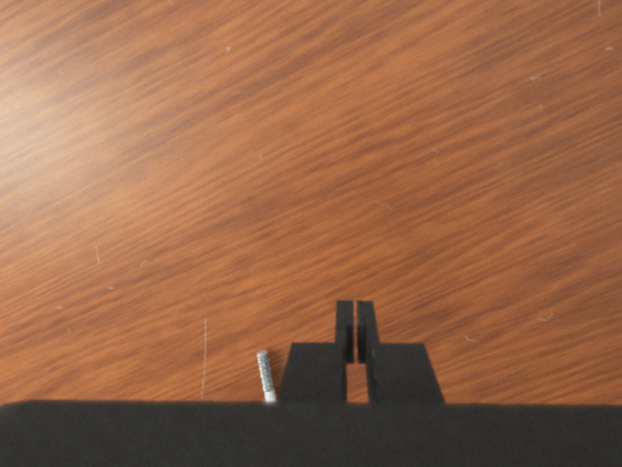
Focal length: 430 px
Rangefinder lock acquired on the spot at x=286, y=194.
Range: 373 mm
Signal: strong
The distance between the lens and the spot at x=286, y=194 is 373 mm.
